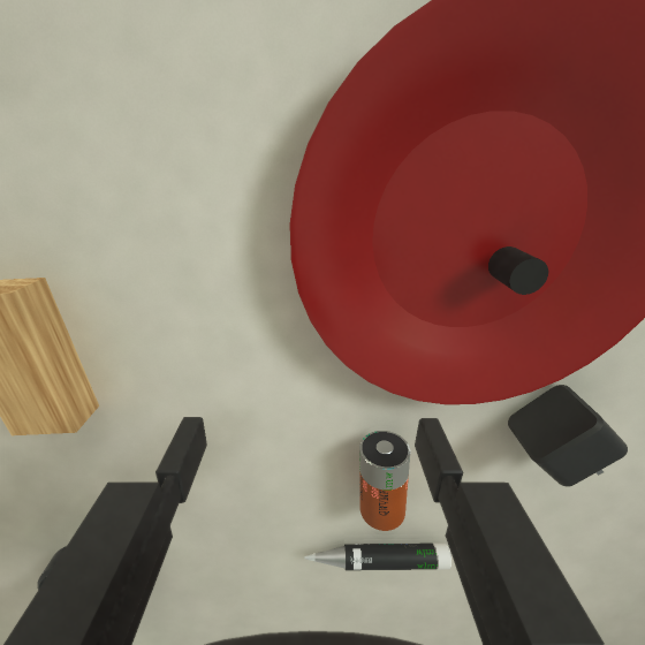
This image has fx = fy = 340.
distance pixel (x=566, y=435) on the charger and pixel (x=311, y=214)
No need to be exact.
19 cm

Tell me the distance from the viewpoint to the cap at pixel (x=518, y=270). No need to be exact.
16 cm

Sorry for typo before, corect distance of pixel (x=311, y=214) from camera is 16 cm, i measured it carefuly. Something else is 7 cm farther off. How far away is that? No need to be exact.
23 cm

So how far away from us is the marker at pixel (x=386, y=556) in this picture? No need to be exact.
29 cm

